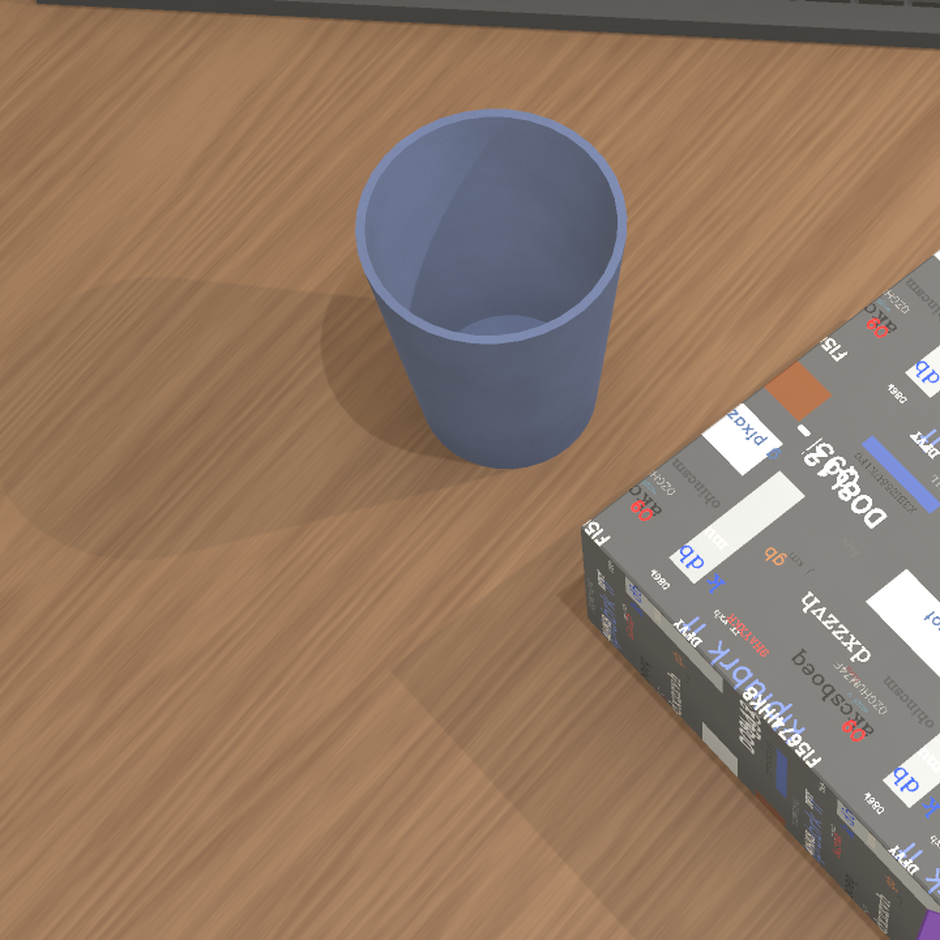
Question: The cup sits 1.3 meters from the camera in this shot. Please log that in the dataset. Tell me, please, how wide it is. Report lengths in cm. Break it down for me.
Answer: Distance ≈ 130.0 cm, as given
Edge pixels: (390, 332), (625, 234)
Size in the image = sqrt((625 - 390)^2 + (332 - 234)^2) = 255 px
Focal length ≈ 4040 px
Real size = distance * size in the image / focal length = 130.0 * 255 / 4040 = 8.2 cm
